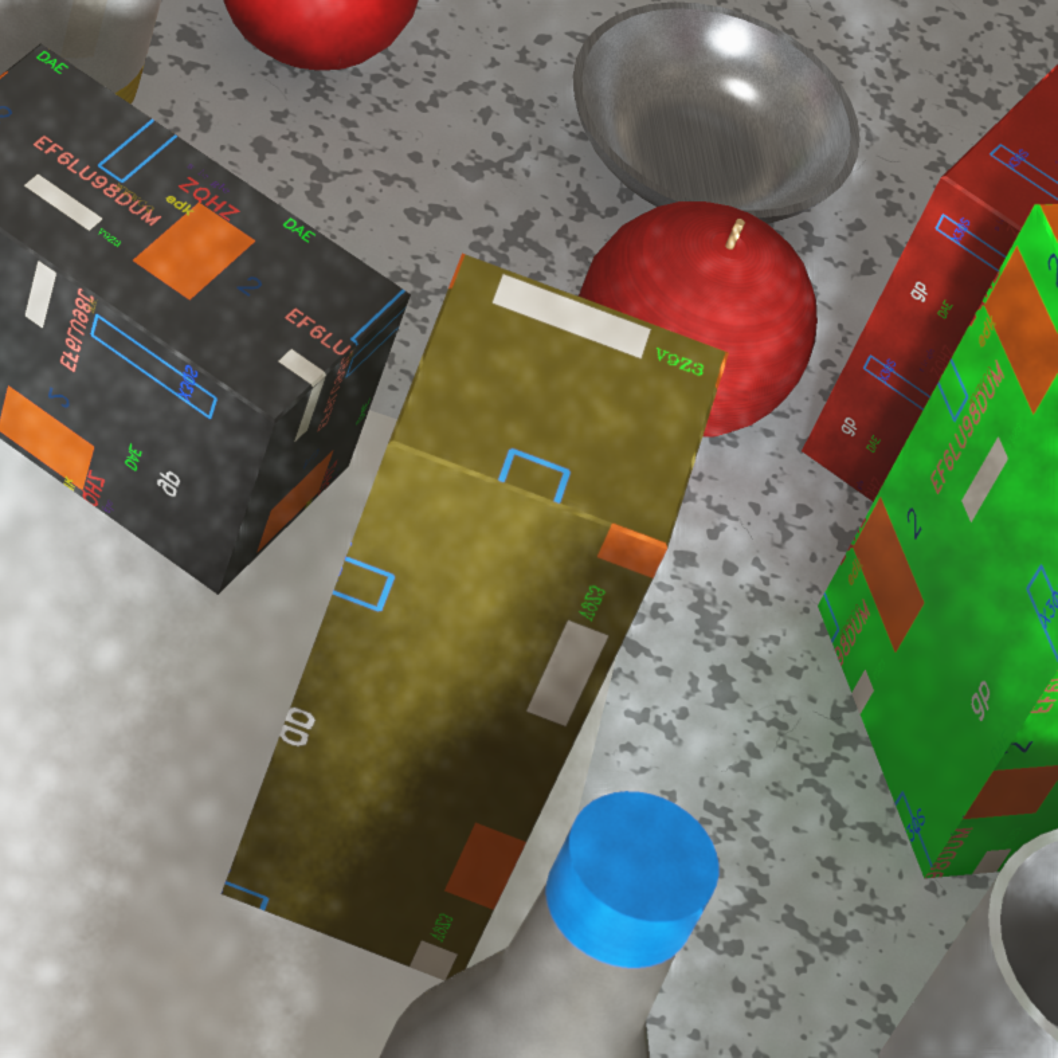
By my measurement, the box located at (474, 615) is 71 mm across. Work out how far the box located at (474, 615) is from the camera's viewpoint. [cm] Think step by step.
Real span = 7.1 cm (as stated)
Edge pixels: (340, 574), (605, 673)
Apparent span = √((605 − 340)² + (673 − 574)²) = 283 px
Focal length ≈ 3730 px
Depth = focal length × real span ÷ apparent span = 3730 × 7.1 ÷ 283 = 93.6 cm
